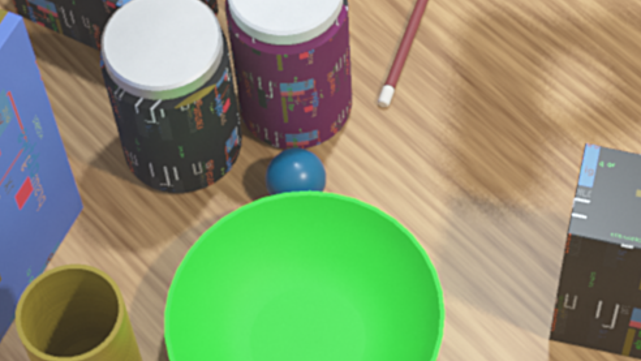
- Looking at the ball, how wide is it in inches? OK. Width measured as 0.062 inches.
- About 1.6 inches, going by the photo. Is 0.062 inches a typo?
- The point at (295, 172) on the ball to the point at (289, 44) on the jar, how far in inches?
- That's roughly 4 inches.
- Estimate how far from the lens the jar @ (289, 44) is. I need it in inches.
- I'd estimate 43.5 inches.
